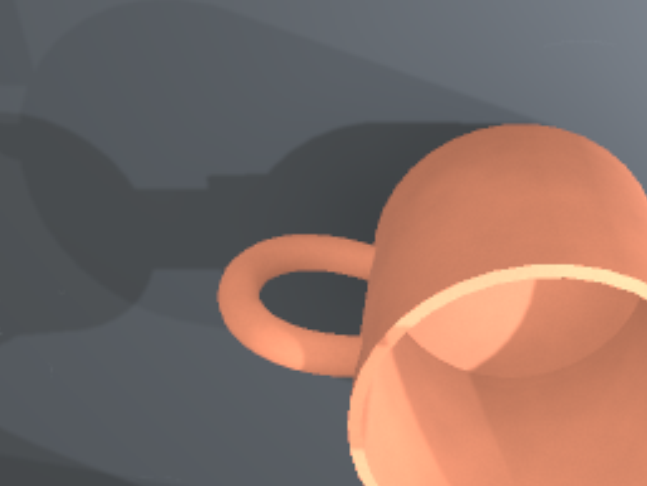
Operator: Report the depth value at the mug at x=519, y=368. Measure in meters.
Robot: Approx. 0.273 m.
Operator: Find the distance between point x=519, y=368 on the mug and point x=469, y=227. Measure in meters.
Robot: Approx. 0.098 m.
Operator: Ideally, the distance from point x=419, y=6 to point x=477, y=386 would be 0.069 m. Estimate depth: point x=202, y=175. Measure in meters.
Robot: Approx. 0.261 m.
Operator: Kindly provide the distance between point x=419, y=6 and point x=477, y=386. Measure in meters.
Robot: Approx. 0.116 m.
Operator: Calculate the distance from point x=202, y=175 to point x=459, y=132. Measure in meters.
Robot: Approx. 0.076 m.
